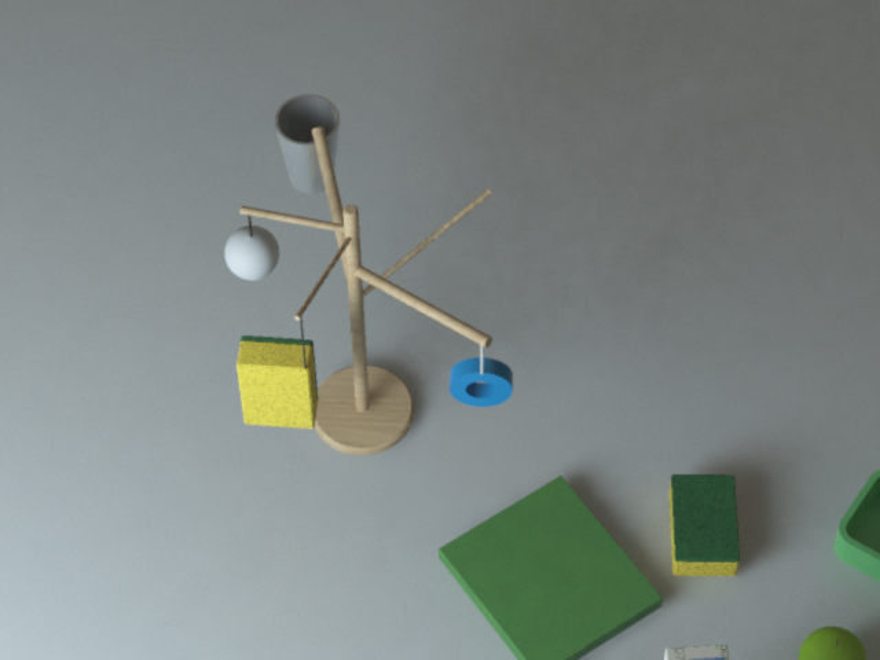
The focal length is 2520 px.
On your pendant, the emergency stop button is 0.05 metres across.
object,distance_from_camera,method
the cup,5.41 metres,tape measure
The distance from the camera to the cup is 5.41 metres.
